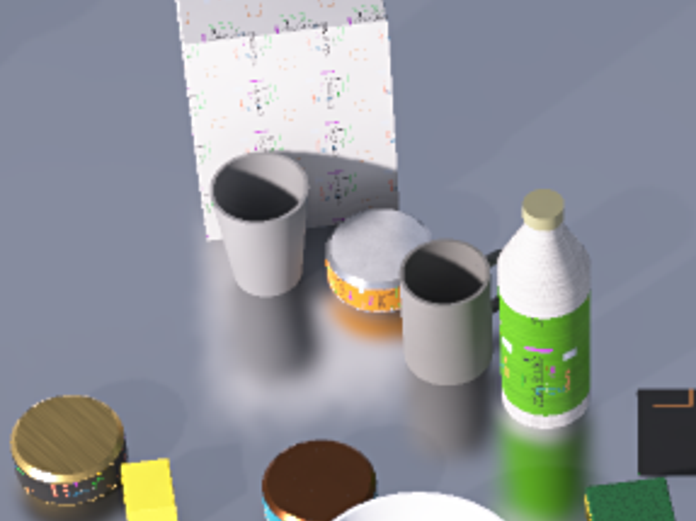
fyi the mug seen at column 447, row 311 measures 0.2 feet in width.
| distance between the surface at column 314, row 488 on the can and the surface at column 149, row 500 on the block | 0.4 feet |
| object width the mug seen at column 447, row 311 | 0.2 feet |
